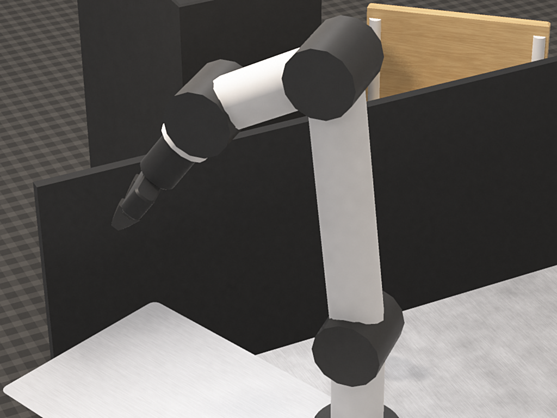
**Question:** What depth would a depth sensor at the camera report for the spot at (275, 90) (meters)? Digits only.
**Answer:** 2.16

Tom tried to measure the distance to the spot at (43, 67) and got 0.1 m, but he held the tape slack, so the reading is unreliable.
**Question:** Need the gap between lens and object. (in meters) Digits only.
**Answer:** 5.44

